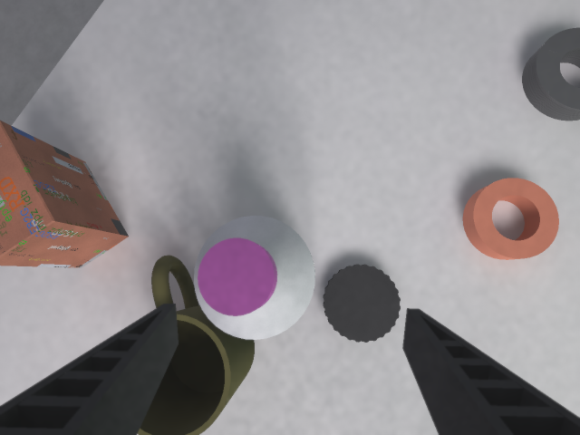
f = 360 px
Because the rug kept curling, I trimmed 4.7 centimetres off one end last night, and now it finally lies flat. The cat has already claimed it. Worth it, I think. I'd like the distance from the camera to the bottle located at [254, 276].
I'd estimate 14.1 centimetres.

